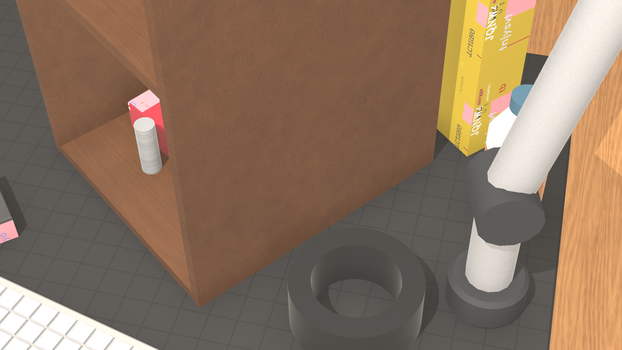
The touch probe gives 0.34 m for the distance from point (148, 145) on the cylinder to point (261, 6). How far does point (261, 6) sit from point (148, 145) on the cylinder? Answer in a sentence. No need to estimate: it's 0.34 m.
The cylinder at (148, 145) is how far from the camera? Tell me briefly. 1.122 m from the camera.
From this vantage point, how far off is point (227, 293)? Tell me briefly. Depth: 1.052 m.
